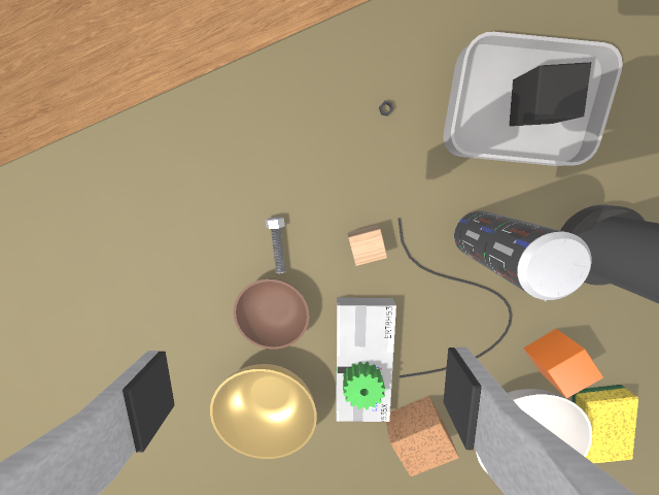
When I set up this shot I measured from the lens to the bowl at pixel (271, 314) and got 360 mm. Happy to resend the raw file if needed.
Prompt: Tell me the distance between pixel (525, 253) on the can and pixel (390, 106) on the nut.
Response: 186 mm

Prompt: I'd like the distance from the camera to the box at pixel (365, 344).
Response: 346 mm

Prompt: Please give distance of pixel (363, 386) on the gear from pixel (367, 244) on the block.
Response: 157 mm

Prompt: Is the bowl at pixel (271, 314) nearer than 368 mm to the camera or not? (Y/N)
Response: Y

